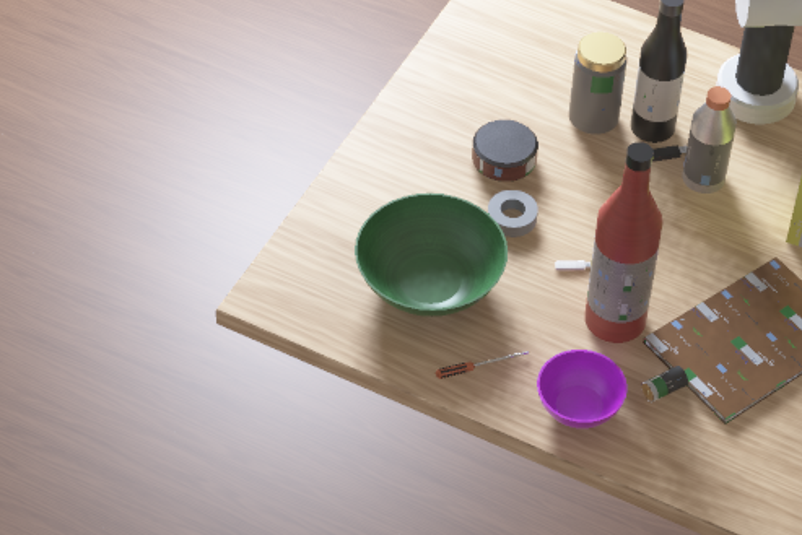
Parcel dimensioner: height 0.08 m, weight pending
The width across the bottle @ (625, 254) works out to 0.07 m.
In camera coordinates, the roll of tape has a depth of 2.69 m.
